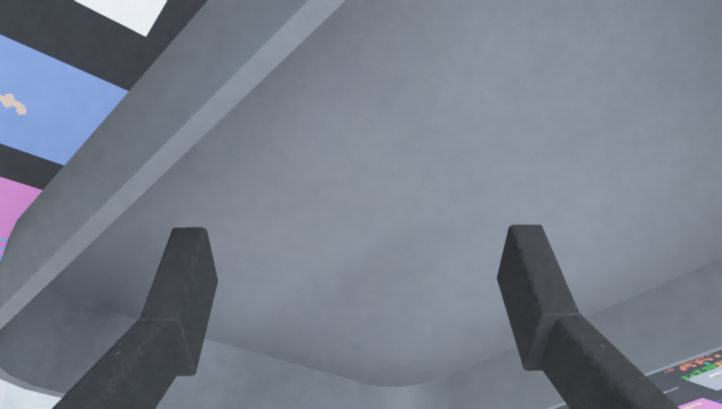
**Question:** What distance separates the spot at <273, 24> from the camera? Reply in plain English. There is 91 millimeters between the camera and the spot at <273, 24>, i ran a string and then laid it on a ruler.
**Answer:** Using the given value, 91 millimeters.

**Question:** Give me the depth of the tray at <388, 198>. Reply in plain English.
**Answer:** That's 181 millimeters.

